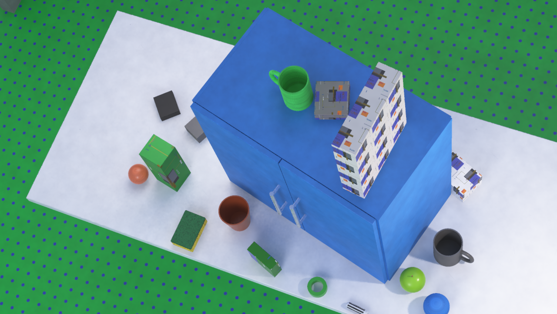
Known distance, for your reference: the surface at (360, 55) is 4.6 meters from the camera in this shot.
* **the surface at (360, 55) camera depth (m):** 4.6
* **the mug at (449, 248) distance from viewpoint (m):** 3.44
